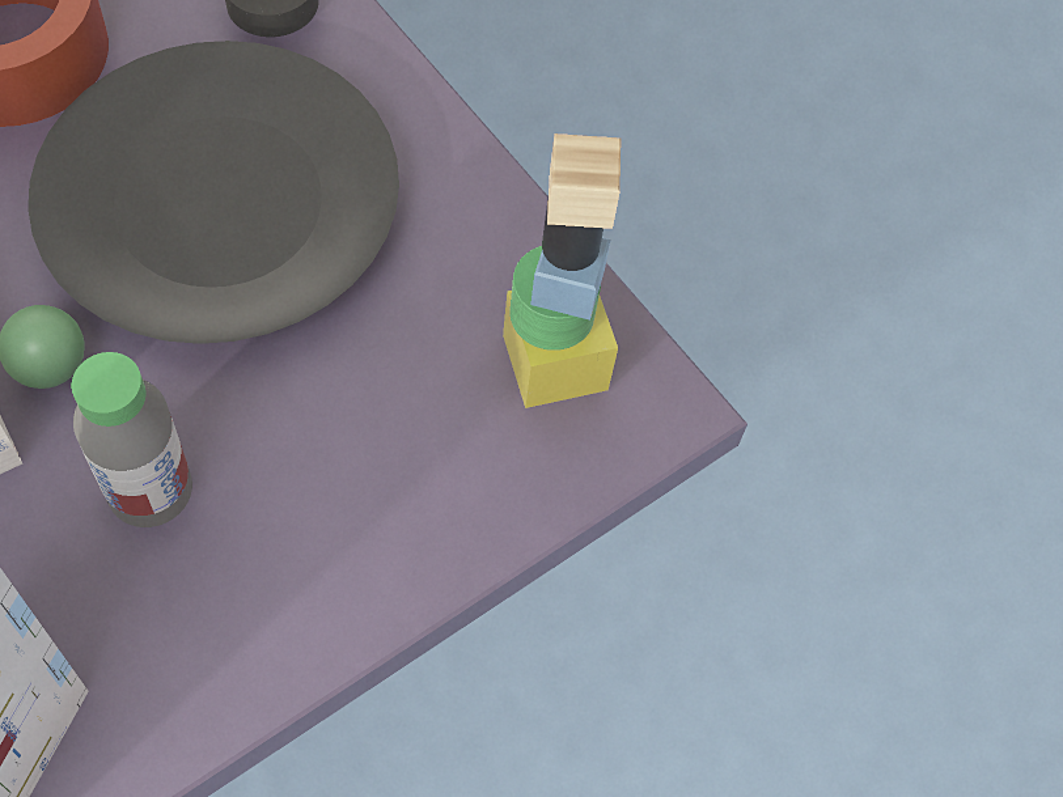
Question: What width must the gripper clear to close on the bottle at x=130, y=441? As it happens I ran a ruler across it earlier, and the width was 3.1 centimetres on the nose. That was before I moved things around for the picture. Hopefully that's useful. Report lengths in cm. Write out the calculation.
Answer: True size ≈ 3.1 cm (your figure)
No estimate is needed, so the answer is 3.1 cm.
